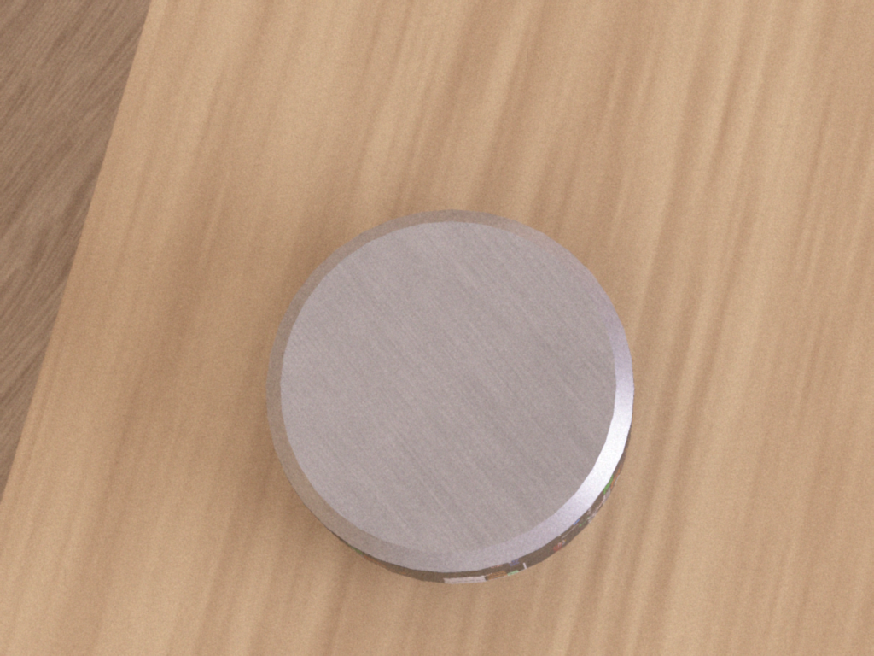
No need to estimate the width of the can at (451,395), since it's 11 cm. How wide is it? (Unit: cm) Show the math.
True span ≈ 11.0 cm (from the question)
There's nothing to calculate: the width is 11.0 cm.
